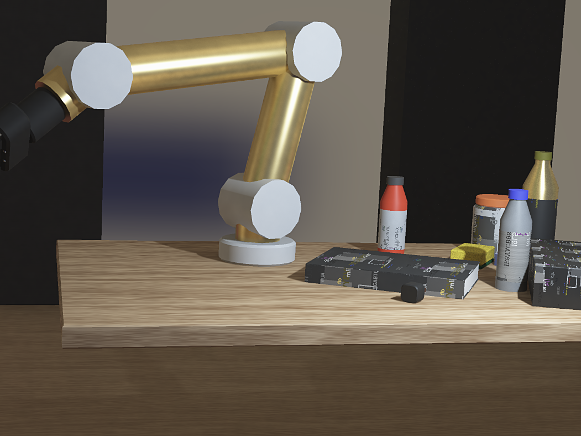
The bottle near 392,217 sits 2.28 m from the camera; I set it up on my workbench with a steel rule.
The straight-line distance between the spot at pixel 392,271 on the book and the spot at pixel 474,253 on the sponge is 0.31 m.
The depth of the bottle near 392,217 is 2.28 m.
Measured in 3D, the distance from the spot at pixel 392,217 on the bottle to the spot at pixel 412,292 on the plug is 0.42 m.
